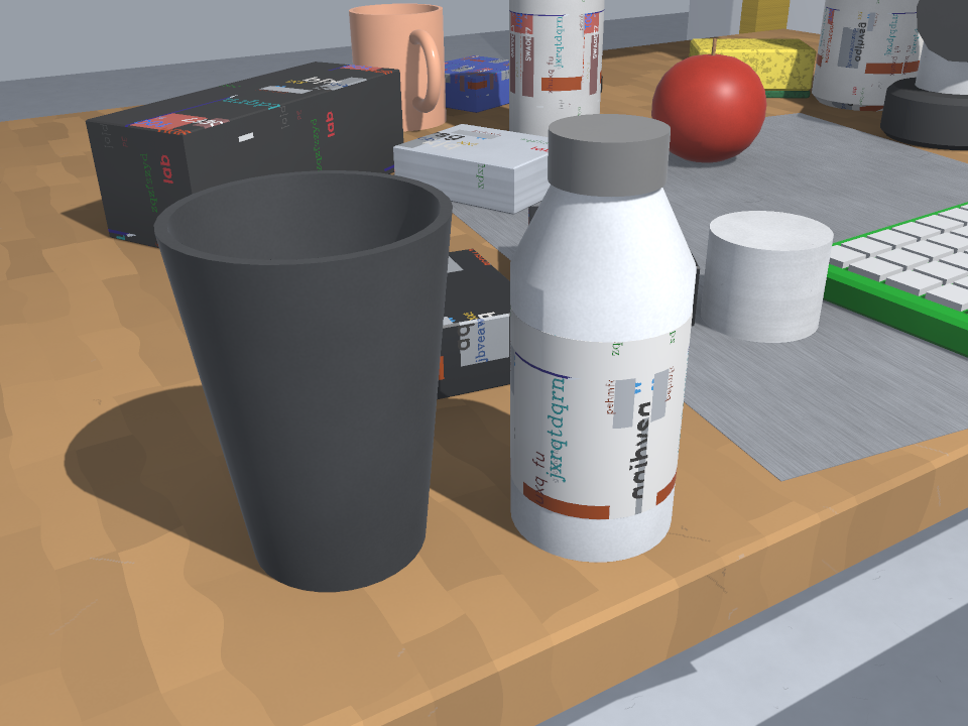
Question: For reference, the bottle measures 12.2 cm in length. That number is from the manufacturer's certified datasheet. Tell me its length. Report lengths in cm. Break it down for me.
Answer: True size ≈ 12.2 cm (as stated)
Answer: 12.2 cm
